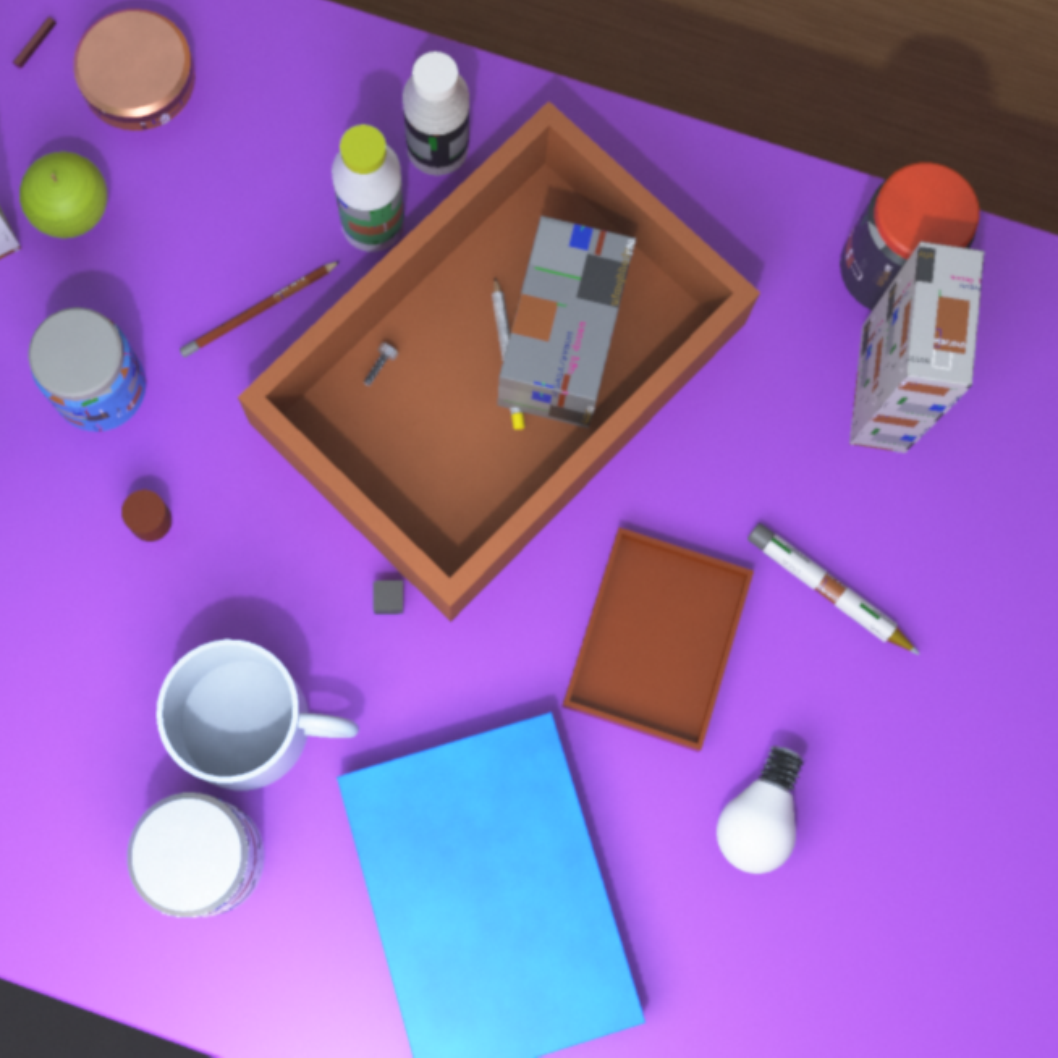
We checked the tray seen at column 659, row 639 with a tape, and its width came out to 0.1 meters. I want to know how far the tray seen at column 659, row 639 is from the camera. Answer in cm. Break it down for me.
True span ≈ 10.0 cm, as given
Edges: (589, 618), (726, 661)
Span in pixels = √((726 - 589)² + (661 - 618)²) = 144 px
Focal length ≈ 1930 px
Depth = focal length · true span / span in pixels = 1930 · 10.0 / 144 = 134.0 cm
